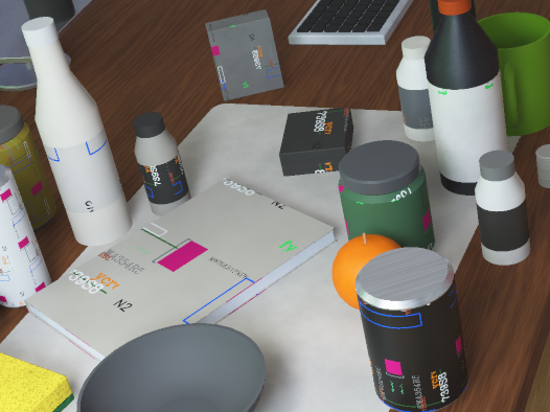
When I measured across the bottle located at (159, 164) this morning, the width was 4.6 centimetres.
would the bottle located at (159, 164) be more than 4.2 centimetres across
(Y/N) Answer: Y
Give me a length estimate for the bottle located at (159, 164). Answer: It's 11.1 centimetres long.
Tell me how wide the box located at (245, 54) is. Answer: 7.8 centimetres wide.
